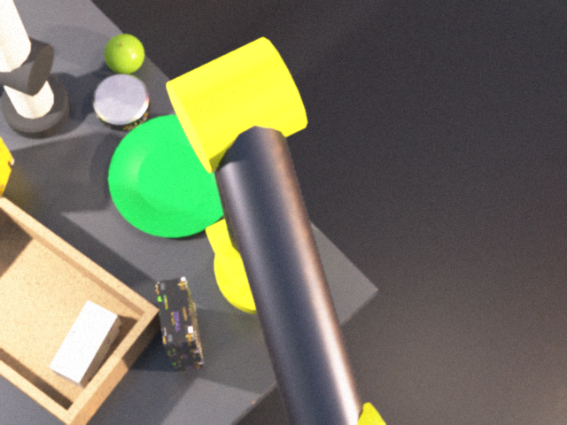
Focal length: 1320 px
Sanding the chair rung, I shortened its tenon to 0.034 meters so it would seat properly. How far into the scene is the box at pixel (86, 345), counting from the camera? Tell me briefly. The depth is 1.85 meters.
